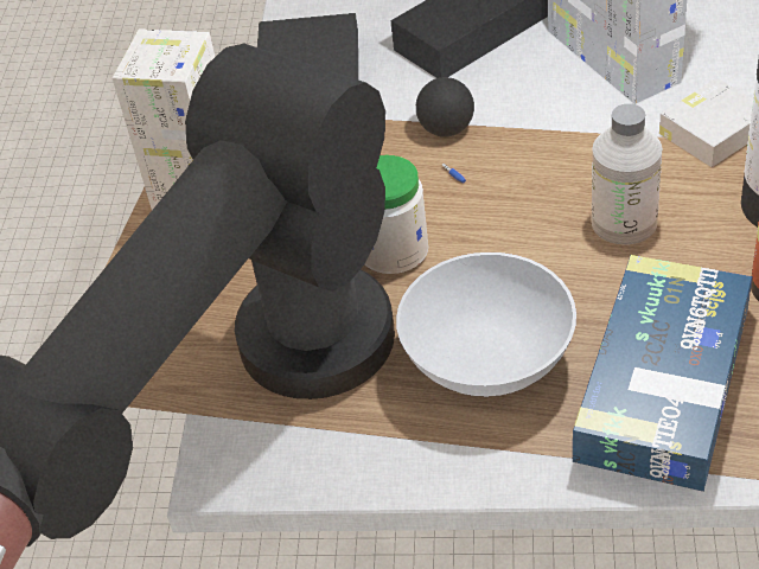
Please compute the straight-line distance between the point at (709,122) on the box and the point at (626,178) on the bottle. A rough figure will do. Close to 0.2 meters.
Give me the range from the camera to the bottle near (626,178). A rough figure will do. Depth: 1.2 meters.
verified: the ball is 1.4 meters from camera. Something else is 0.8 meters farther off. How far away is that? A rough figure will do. That comes to 2.2 meters.
